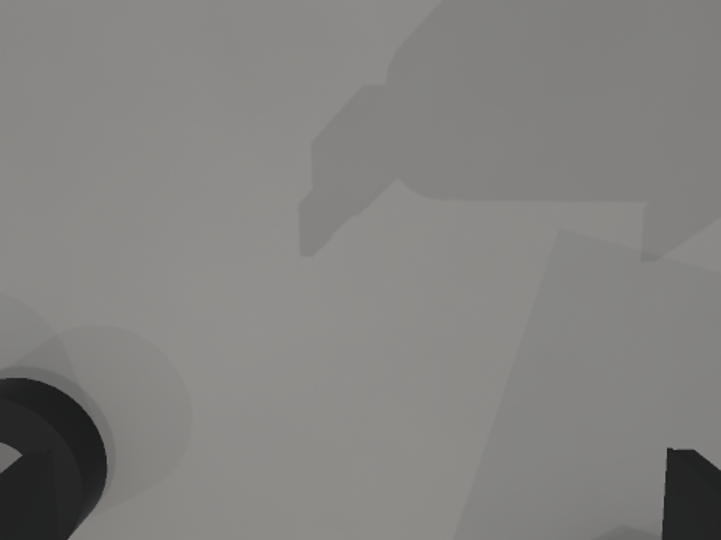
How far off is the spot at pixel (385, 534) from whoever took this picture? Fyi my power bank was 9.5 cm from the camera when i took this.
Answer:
23 cm
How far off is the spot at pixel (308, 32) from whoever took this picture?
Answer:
20.2 cm
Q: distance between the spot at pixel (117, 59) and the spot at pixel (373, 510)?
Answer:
17.9 cm
